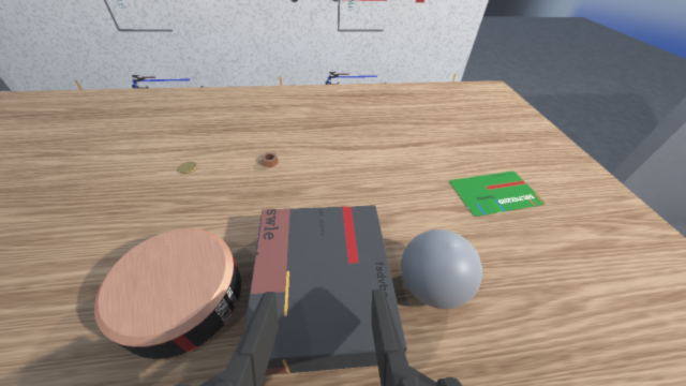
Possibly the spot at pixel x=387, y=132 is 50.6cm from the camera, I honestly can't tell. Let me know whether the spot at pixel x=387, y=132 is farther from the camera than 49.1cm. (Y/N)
N
